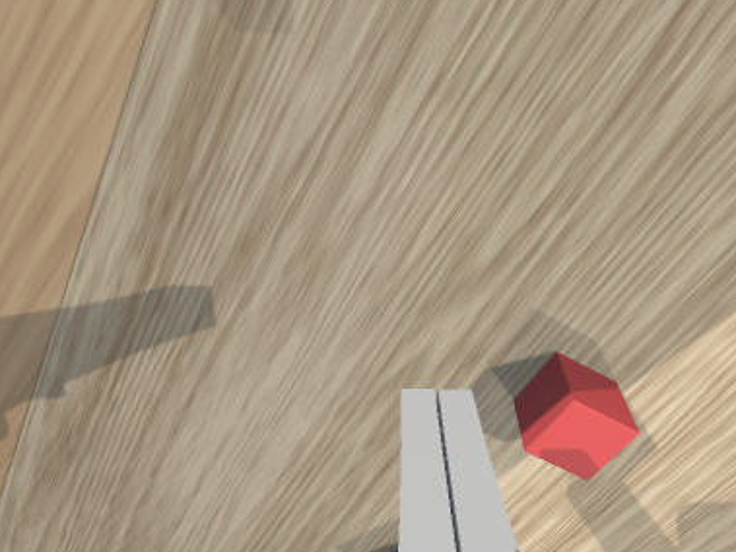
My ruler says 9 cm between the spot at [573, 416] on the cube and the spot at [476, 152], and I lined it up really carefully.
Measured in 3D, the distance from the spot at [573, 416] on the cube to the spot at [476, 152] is 9 cm.
